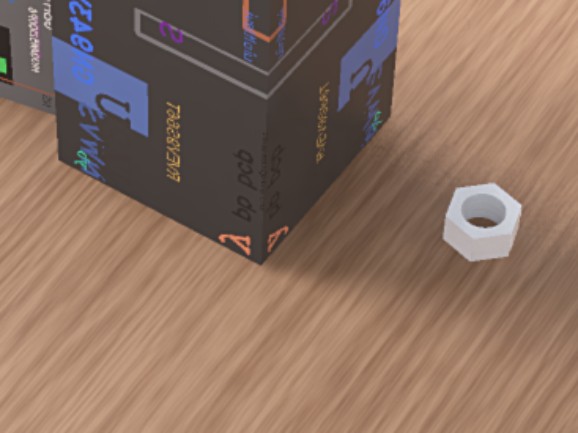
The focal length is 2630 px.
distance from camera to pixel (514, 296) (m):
0.736
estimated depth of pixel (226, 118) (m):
0.703
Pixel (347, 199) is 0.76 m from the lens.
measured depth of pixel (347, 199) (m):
0.76
